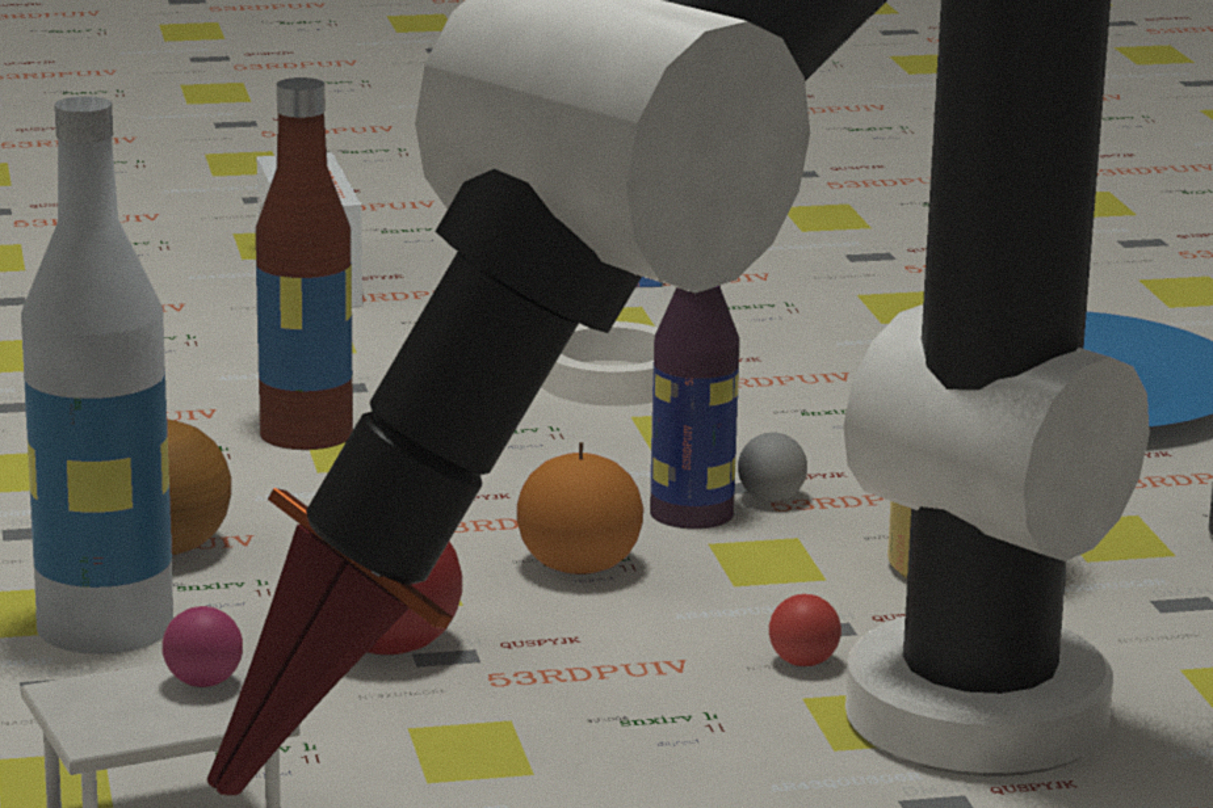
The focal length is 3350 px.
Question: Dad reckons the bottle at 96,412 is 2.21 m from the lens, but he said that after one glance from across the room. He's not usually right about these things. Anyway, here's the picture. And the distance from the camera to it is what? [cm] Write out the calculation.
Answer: True span ≈ 30.6 cm
Endpoints: (84, 96), (104, 652)
Span in the image = √((104 - 84)² + (652 - 96)²) = 556 px
Depth = focal length × true span / span in the image = 3350 × 30.6 / 556 = 184.4 cm
